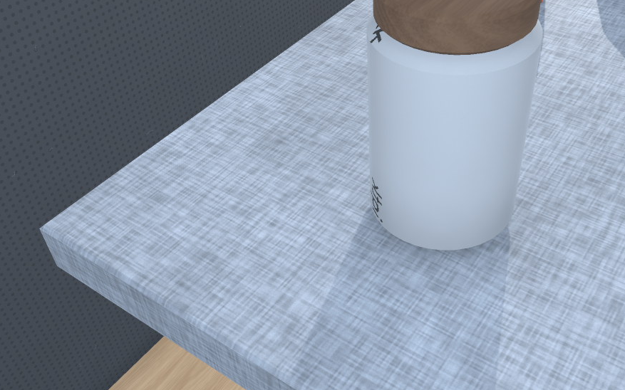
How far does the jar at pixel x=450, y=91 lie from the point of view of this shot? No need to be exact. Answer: ~23 cm
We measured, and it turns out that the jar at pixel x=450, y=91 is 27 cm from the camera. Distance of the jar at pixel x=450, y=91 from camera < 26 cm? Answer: No
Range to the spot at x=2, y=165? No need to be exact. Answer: ~84 cm
